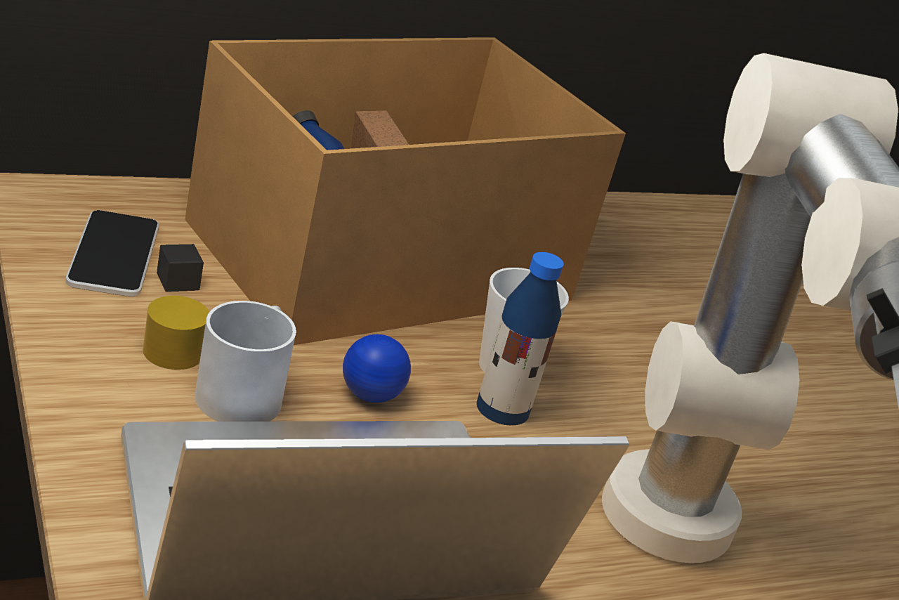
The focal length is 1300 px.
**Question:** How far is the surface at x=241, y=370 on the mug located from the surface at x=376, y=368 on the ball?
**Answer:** Around 13.7 cm, point to point.

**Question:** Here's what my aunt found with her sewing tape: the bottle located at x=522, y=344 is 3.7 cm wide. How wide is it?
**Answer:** 3.7 cm wide.

